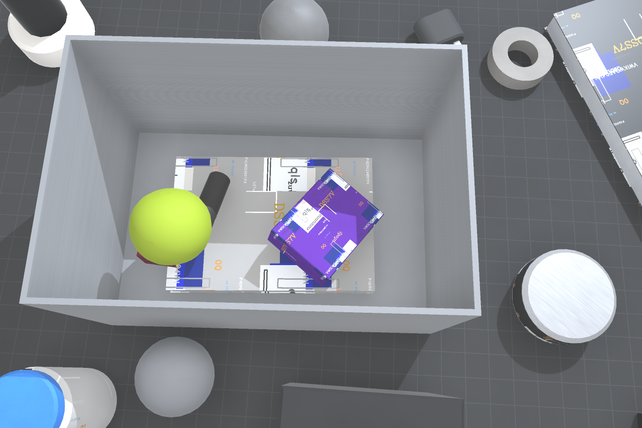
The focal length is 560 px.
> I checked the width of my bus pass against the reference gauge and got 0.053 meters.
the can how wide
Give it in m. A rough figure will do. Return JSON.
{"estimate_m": 0.09}
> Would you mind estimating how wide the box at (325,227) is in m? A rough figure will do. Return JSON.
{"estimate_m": 0.09}
